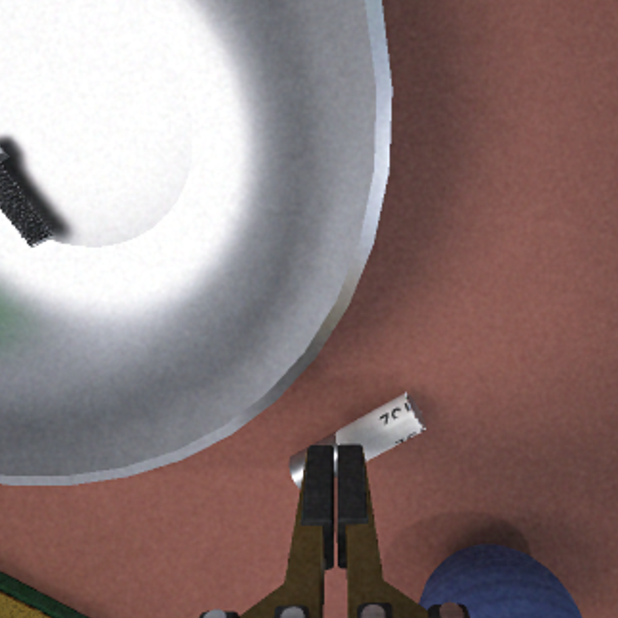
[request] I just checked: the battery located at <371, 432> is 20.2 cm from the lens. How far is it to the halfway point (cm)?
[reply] 10.1 cm.
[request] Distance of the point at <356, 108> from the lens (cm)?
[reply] 12.7 cm.
